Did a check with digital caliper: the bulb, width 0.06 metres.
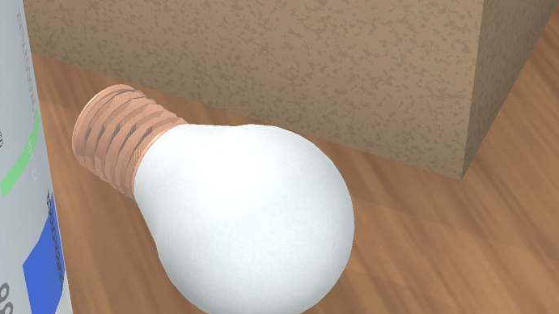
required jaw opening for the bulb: 0.06 metres.
